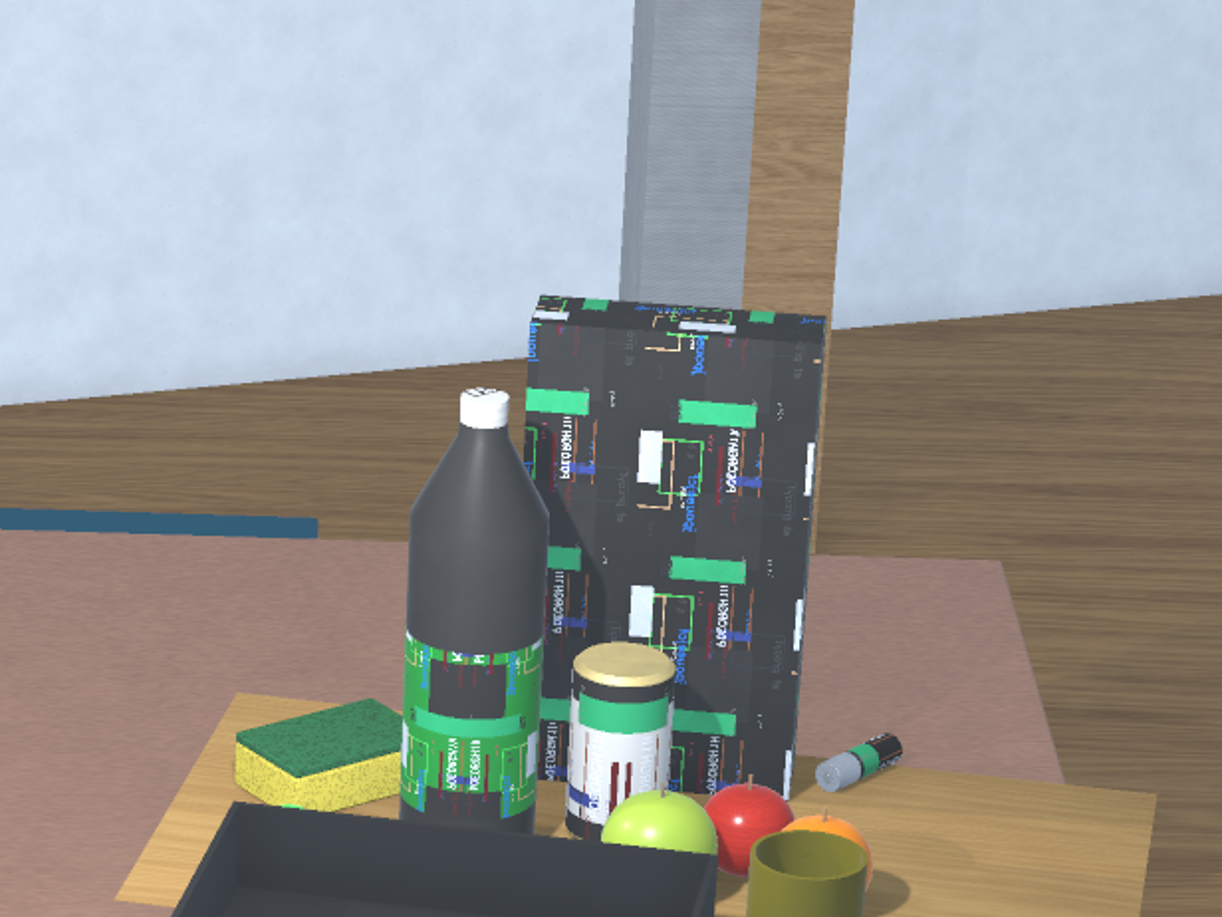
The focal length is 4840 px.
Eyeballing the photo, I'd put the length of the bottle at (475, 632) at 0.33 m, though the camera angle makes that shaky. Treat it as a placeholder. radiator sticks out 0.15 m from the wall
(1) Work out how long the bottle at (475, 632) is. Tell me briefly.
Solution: About 0.28 m.
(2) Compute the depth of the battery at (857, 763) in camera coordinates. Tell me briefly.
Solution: 3.23 m from the camera.
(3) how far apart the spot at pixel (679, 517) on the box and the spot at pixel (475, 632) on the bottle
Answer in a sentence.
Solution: I get 0.2 m.
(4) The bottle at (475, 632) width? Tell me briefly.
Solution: 0.09 m
